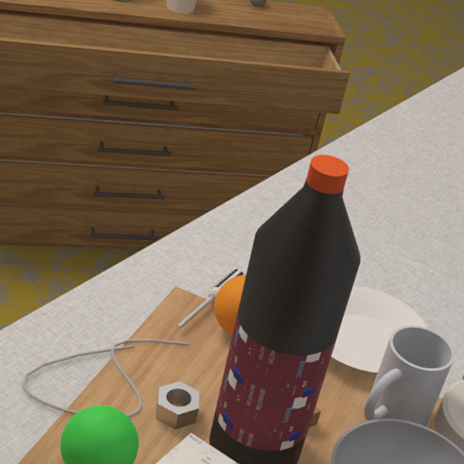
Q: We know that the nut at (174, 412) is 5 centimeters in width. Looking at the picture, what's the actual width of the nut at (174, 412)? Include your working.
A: Physical span = 5.0 cm (from the question)
There's nothing to calculate: the width is 5.0 cm.
